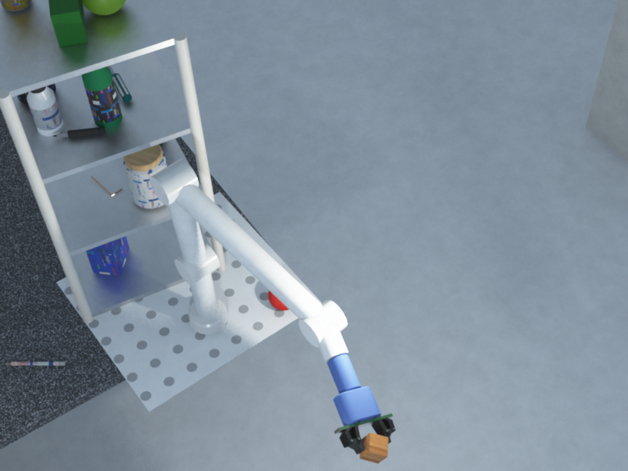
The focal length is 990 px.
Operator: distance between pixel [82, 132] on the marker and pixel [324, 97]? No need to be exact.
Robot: The straight-line distance between pixel [82, 132] on the marker and pixel [324, 97] is 6 ft.
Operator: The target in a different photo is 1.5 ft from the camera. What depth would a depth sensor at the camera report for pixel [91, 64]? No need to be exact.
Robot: The camera is separated from pixel [91, 64] by 5 ft.
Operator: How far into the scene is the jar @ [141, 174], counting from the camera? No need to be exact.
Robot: Relative to the camera, the jar @ [141, 174] sits at a depth of 6 ft.
